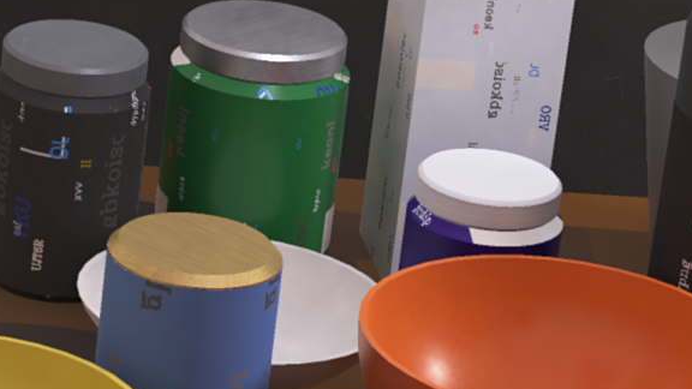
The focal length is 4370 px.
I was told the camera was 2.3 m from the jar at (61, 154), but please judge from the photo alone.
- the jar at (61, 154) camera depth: 1.99 m
